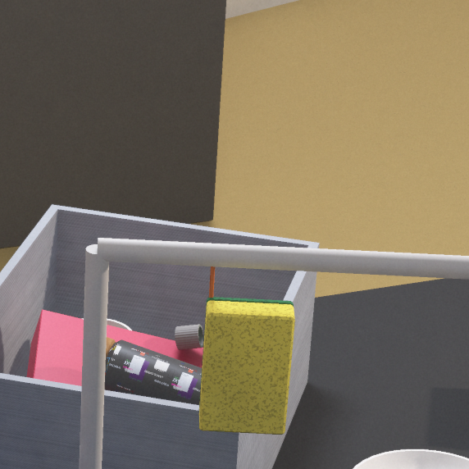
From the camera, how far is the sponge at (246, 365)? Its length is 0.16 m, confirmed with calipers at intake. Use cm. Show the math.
Real span = 16.0 cm (from the question)
Opposite edges: (242, 432), (251, 298)
Apparent span = sqrt((251 - 242)**2 + (432 - 298)**2) = 134 px
Focal length ~ 2110 px
Distance from the camera = focal length * real span / apparent span = 2110 * 16.0 / 134 = 251.9 cm
